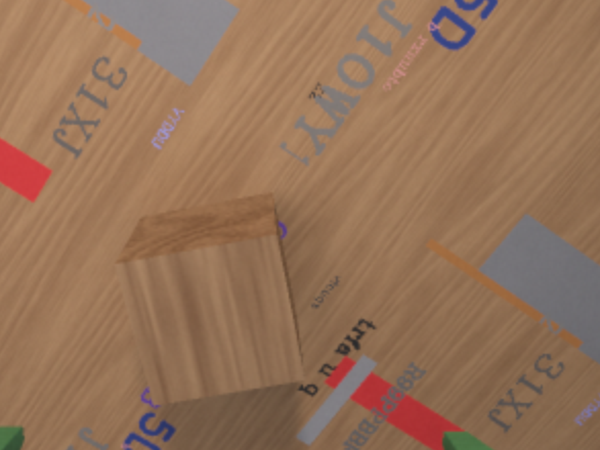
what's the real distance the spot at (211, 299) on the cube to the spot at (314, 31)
12 cm.
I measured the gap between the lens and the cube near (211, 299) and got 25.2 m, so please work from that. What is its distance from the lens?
That 25.2 m doesn't fit this picture. I'd estimate 25.2 cm.
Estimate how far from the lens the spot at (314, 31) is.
28.5 cm.
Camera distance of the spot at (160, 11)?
27.8 cm.
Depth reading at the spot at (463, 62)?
29.3 cm.
